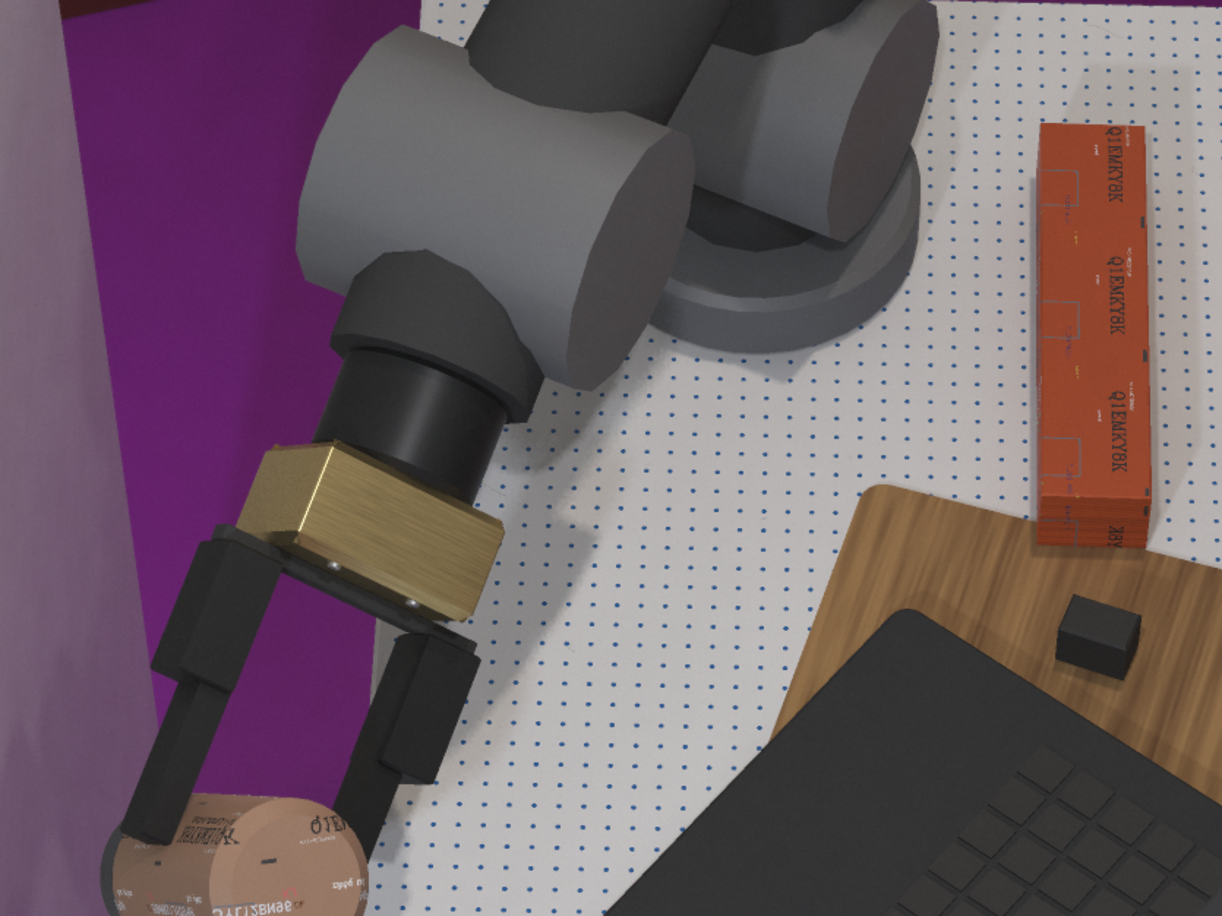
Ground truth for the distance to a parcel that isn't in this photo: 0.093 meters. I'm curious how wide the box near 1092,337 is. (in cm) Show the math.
Distance from the camera ≈ 216.3 cm
Edges: (1036, 335), (1148, 335)
Size in pixels = 1148 − 1036 = 112 px
Focal length ≈ 5360 px
Real size = distance from the camera × size in pixels / focal length = 216.3 × 112 / 5360 = 4.5 cm
